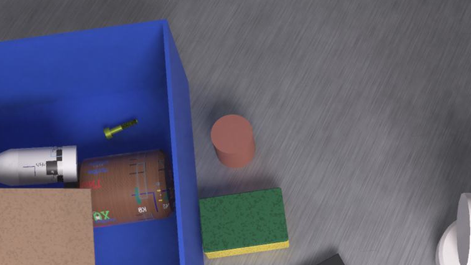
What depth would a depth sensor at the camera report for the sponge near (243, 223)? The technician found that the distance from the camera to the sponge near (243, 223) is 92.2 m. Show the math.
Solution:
92.2 m can't be right, so I'll go by the picture.
Physical size ~ 7.2 cm
Endpoints: (238, 193), (247, 252)
Size in the image = sqrt((247 - 238)**2 + (252 - 193)**2) = 60 px
Focal length ~ 760 px
Distance = focal length * physical size / size in the image = 760 * 7.2 / 60 = 91.2 cm
